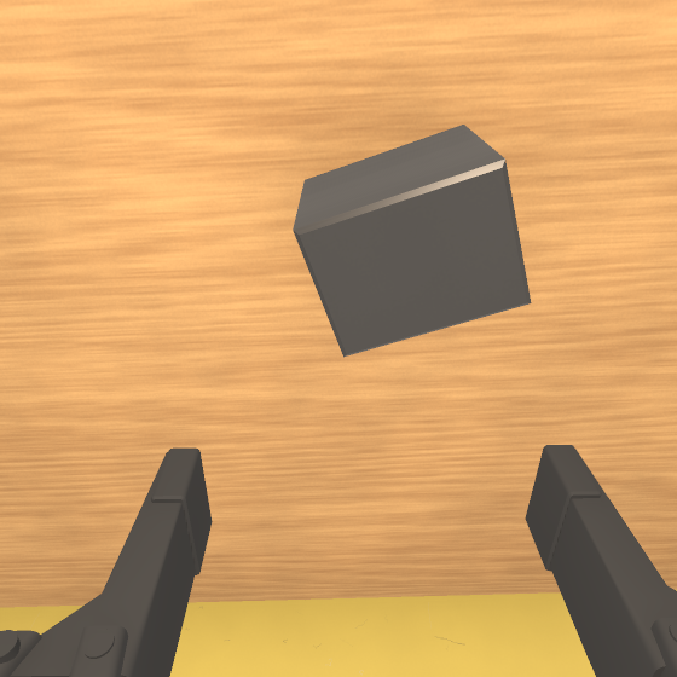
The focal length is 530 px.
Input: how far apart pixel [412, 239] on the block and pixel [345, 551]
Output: 184 mm
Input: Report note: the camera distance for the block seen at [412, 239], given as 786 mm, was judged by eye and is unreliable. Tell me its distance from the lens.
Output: 126 mm
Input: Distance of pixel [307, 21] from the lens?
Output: 146 mm
